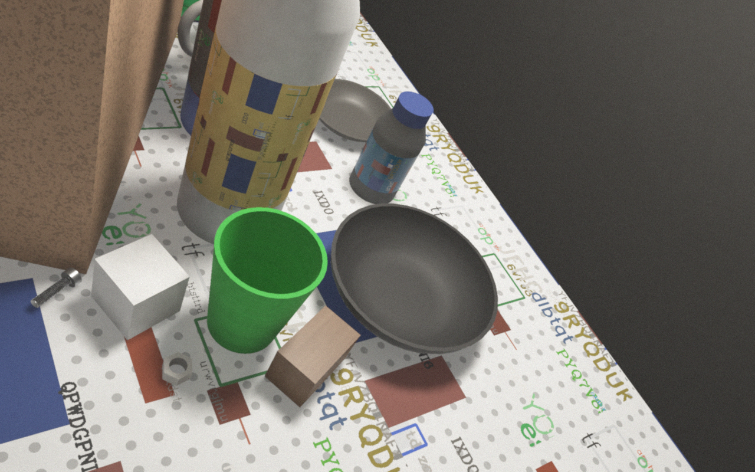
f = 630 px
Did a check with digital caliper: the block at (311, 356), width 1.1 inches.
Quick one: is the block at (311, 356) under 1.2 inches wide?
Yes
